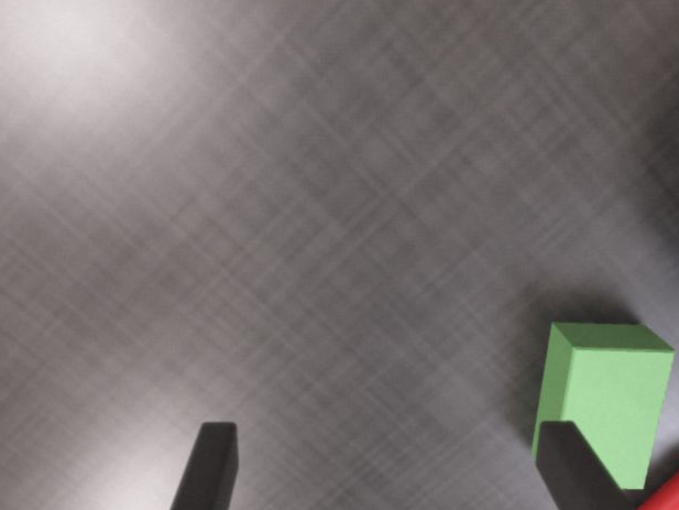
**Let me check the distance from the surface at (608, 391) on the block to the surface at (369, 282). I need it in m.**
Around 0.09 m.

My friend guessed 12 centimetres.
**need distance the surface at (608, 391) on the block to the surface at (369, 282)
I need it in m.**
Around 0.09 m.

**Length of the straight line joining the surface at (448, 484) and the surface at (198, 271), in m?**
Around 0.132 m.

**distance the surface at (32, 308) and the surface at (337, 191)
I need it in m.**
Around 0.119 m.

